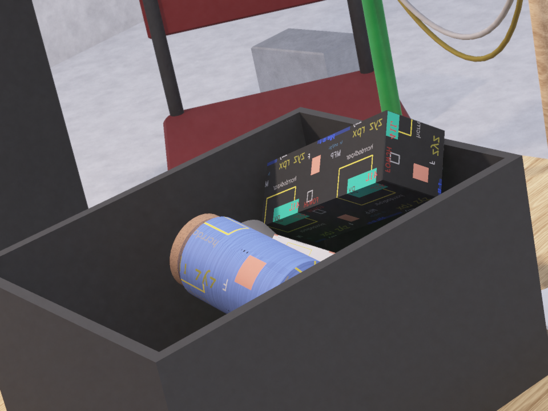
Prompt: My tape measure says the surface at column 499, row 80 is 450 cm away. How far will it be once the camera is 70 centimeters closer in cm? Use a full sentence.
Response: It works out to 380 centimeters.

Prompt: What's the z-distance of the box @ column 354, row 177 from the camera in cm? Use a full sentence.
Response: The distance from the camera to the box @ column 354, row 177 is 147.2 centimeters.

